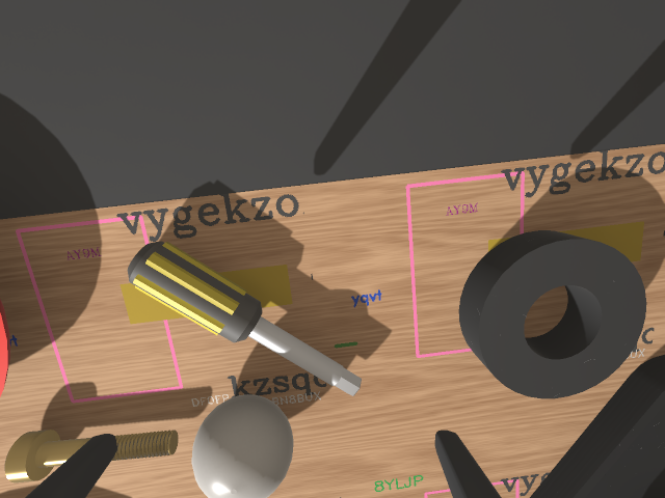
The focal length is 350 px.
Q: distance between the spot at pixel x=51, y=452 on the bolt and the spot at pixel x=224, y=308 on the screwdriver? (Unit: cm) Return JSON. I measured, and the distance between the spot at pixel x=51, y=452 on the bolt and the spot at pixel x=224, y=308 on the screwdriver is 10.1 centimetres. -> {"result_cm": 10.1}
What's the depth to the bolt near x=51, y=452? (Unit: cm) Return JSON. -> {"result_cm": 14.5}
